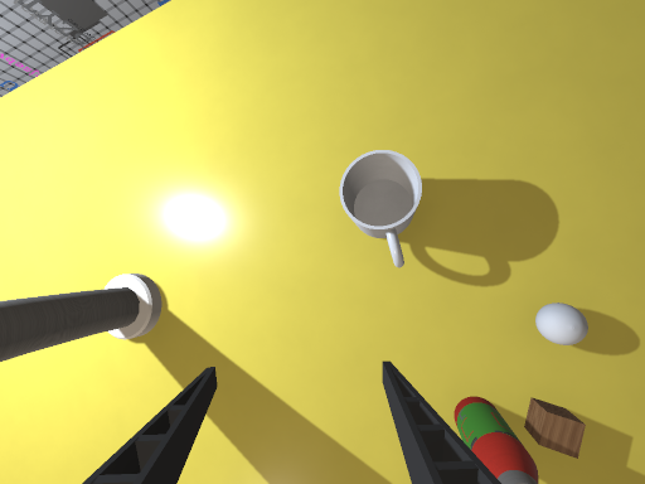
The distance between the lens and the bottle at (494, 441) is 23.7 cm.
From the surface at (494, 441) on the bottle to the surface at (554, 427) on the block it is 8.4 cm.
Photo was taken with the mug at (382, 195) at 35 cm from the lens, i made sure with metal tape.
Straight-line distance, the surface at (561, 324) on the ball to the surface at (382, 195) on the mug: 21.3 cm.
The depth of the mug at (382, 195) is 35 cm.
